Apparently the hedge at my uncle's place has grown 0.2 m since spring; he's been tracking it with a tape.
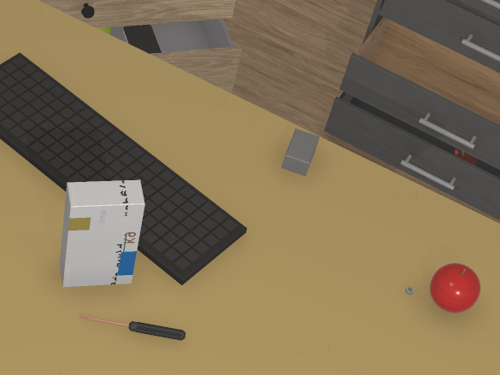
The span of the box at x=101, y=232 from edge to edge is 0.09 m.
